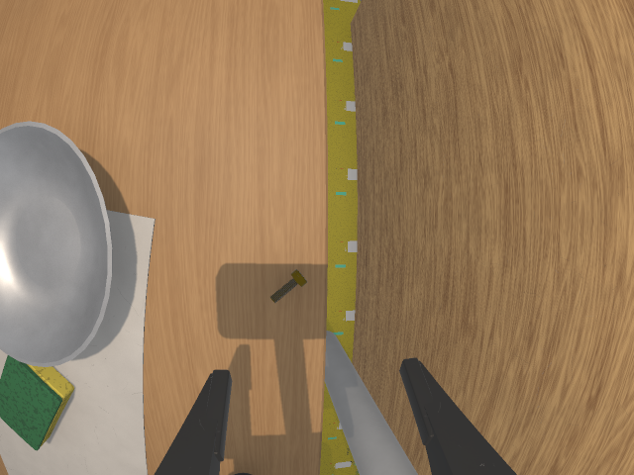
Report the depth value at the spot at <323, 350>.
approximately 215 millimeters
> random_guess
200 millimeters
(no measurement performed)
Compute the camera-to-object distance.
approximately 215 millimeters
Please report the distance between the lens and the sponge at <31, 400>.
approximately 151 millimeters
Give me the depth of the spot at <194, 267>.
approximately 196 millimeters
